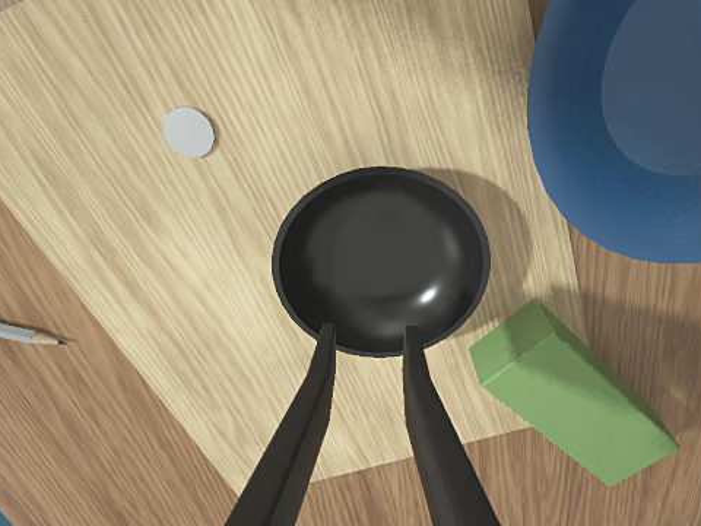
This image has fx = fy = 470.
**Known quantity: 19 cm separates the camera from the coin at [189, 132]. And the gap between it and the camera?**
19 cm.

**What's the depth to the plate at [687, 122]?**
18 cm.

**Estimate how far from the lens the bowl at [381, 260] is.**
21.4 cm.

